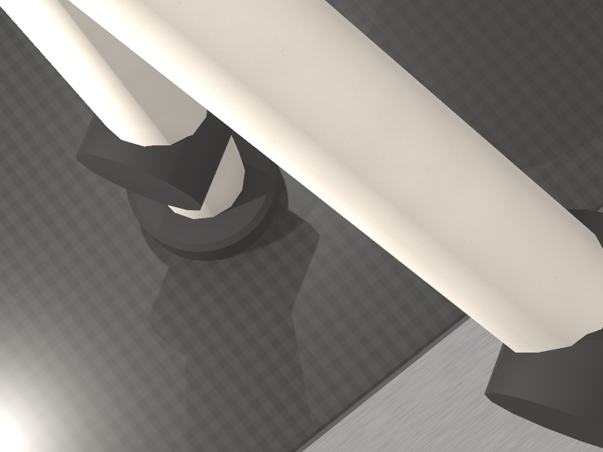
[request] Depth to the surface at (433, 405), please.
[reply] 64.3 in.
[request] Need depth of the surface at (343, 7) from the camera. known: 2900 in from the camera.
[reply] I think there's been a mix-up: it looks like 36.4 in, not 2900 in.
